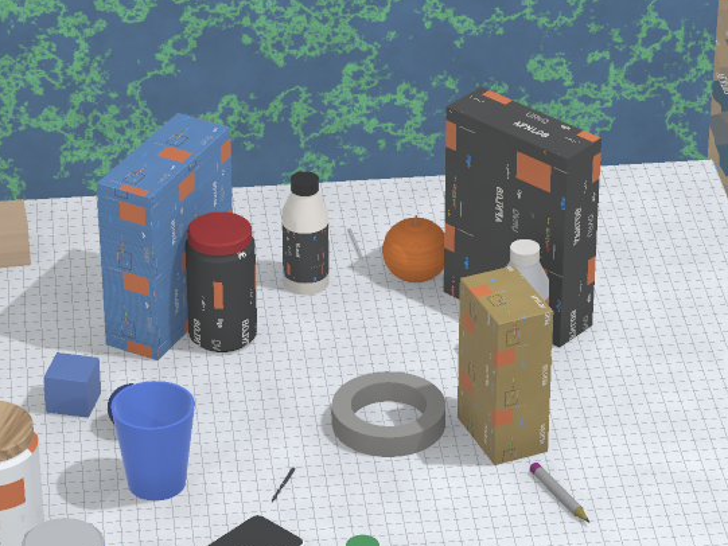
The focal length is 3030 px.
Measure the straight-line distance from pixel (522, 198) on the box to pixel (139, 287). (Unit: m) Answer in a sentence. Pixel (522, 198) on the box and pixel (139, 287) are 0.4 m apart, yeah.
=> It comes to 0.4 m.
